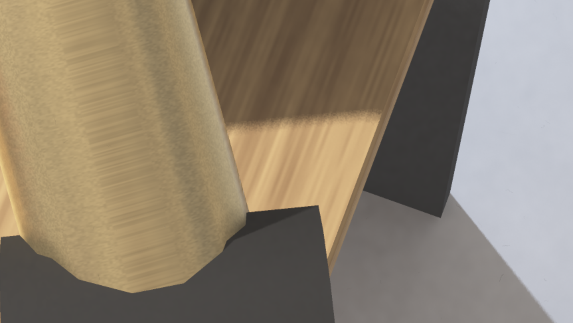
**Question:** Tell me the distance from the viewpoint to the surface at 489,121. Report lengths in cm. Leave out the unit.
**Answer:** 202.8

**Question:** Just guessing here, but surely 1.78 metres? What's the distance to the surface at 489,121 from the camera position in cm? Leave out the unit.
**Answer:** 202.8

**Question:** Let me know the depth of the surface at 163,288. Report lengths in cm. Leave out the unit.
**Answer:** 94.3

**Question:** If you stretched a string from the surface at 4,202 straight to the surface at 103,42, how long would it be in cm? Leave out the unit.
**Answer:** 33

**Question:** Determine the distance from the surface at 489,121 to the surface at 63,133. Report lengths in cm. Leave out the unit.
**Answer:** 111.1

